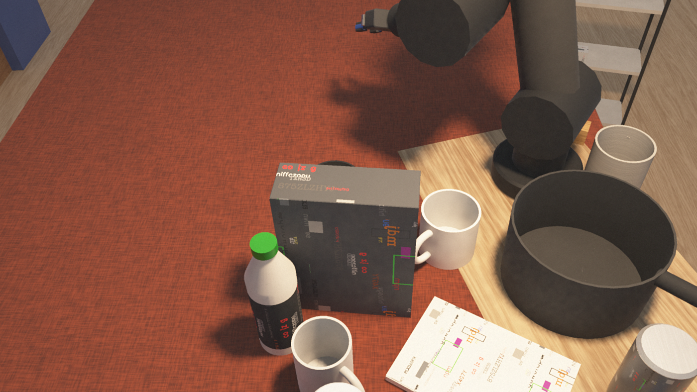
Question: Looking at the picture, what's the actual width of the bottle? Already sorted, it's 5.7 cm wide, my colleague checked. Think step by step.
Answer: Actual size ≈ 5.7 cm (given)
There's nothing to calculate: the width is 5.7 cm.
